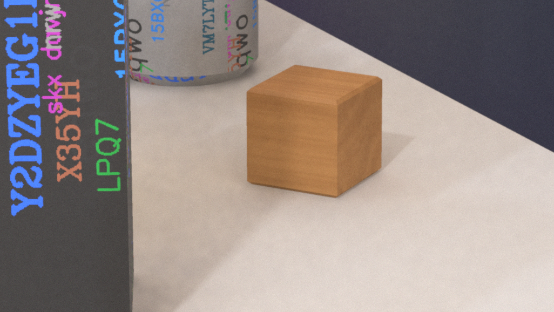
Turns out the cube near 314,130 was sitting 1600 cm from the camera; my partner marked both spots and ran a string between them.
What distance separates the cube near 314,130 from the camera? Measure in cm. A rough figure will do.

1600 cm can't be right. It looks like about 94 cm.

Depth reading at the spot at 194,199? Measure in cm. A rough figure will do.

Approximately 94 cm.

